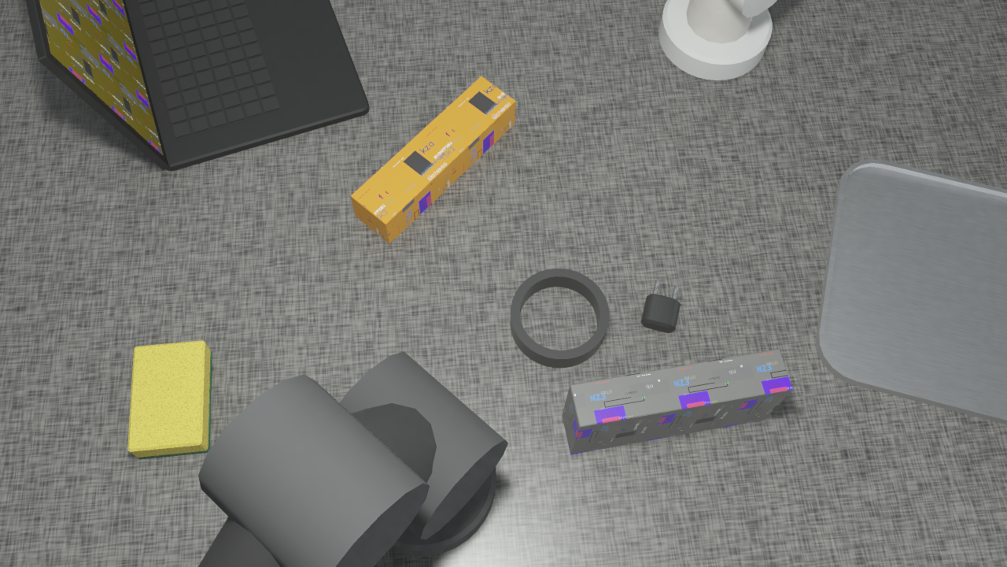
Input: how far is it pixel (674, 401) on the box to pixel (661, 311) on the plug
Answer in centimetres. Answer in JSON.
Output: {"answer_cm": 13.3}
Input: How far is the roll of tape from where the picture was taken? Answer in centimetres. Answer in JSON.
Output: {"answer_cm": 91.6}
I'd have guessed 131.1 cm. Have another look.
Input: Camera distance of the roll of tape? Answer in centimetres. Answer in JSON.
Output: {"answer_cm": 91.6}
